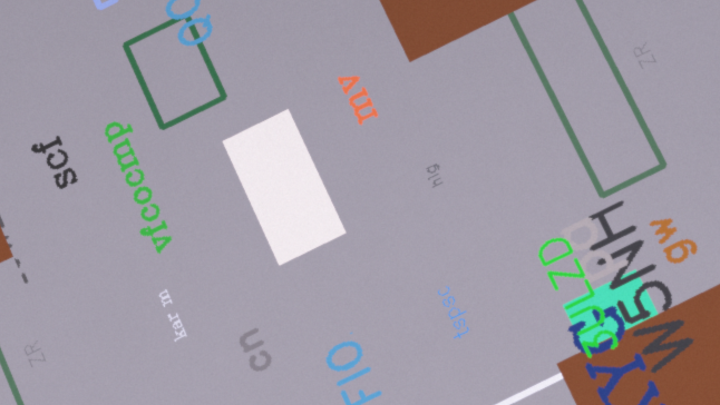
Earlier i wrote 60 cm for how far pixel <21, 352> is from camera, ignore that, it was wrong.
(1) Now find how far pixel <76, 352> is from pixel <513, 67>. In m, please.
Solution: 0.081 m
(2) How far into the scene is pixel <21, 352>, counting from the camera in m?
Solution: 0.658 m
